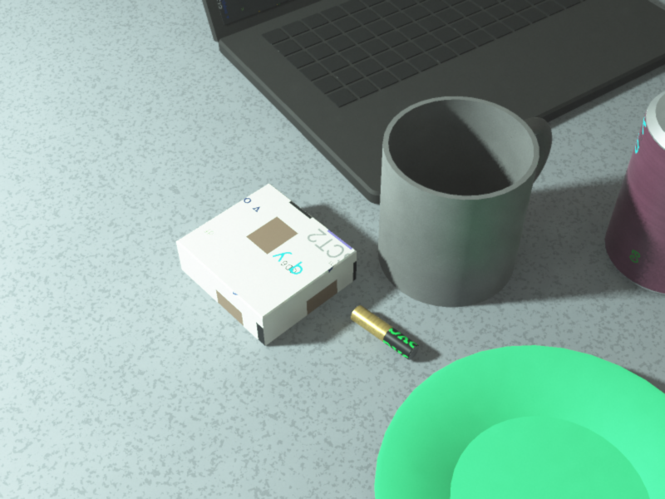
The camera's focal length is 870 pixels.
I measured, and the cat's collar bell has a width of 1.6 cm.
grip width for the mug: 8.5 cm
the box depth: 51.6 cm
